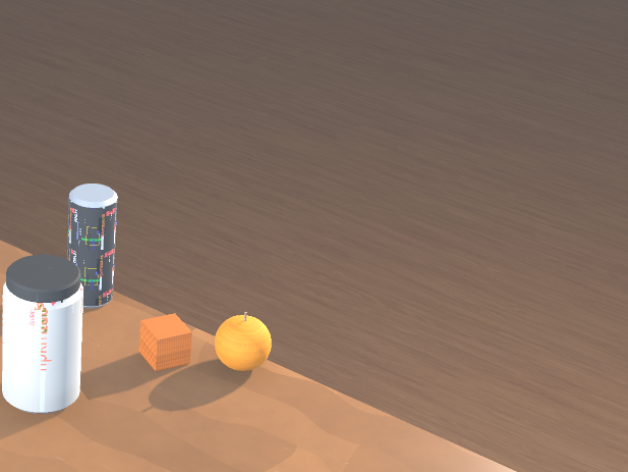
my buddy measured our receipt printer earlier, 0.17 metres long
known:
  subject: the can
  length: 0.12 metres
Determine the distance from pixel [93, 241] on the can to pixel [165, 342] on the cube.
0.13 metres.

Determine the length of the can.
0.12 metres.

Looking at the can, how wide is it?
0.04 metres.

